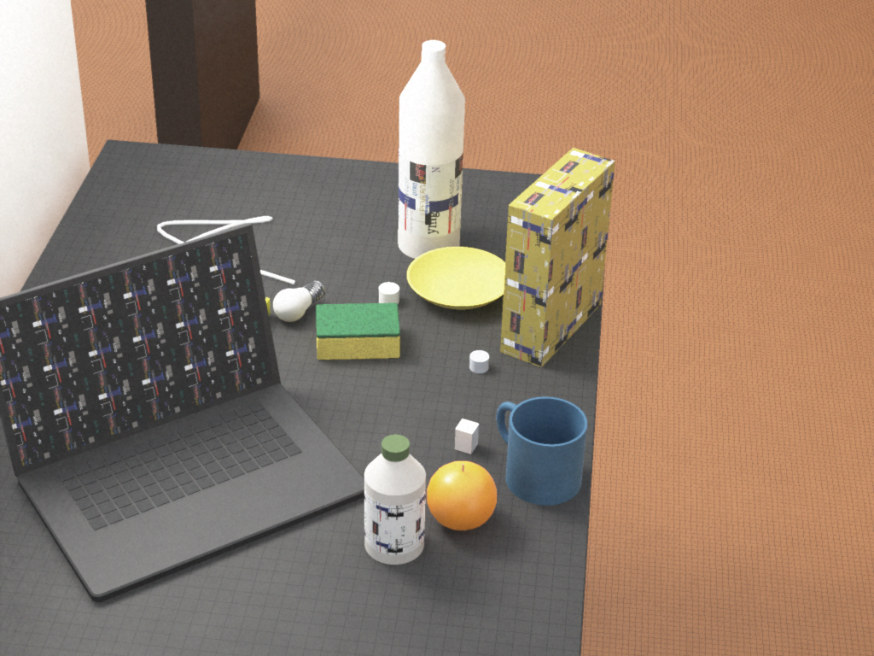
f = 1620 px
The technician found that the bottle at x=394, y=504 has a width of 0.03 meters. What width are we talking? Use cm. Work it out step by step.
Real size = 3.0 cm (as stated)
There's nothing to calculate: the width is 3.0 cm.
